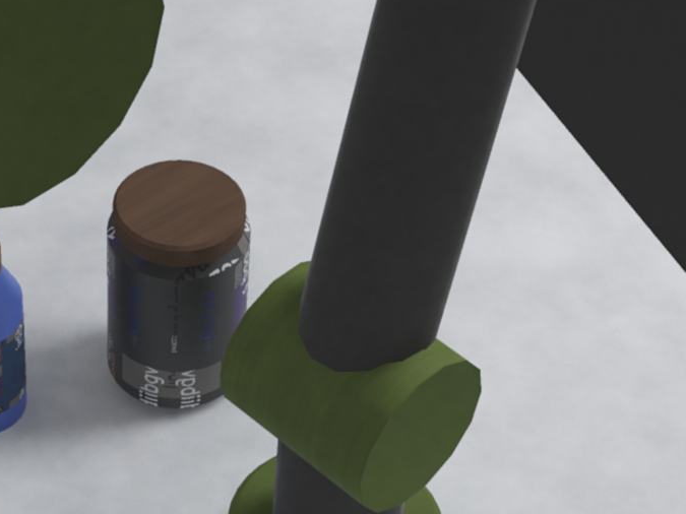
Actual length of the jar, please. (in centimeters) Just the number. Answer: 13.7
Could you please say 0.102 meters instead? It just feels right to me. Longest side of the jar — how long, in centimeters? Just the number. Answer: 13.7
